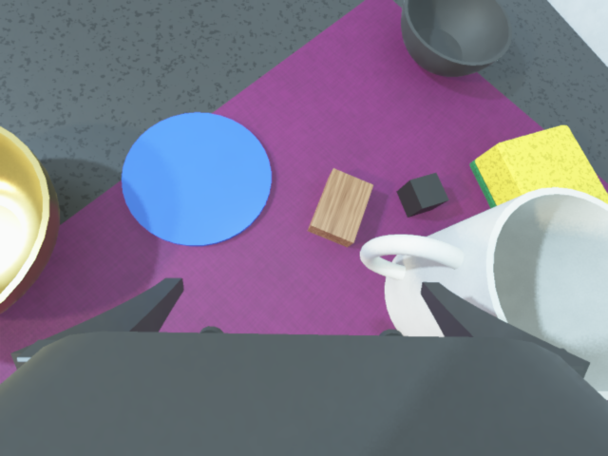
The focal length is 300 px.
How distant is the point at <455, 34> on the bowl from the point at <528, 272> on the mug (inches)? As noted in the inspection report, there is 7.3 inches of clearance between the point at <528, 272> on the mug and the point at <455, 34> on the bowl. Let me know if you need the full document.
7.3
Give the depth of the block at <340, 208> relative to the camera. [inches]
6.7
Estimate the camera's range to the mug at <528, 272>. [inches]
6.1
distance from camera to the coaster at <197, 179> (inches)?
6.8
